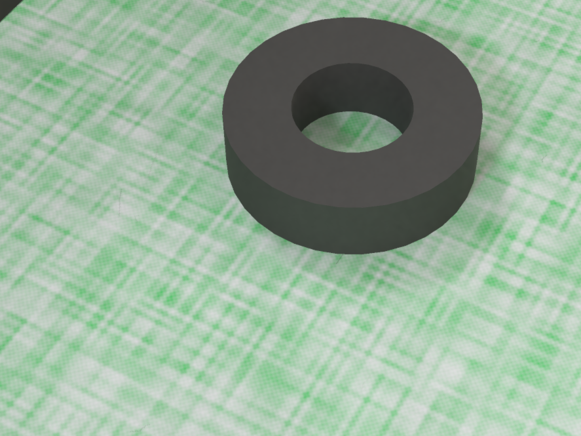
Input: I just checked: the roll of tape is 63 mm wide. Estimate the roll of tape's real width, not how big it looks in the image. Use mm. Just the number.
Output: 63
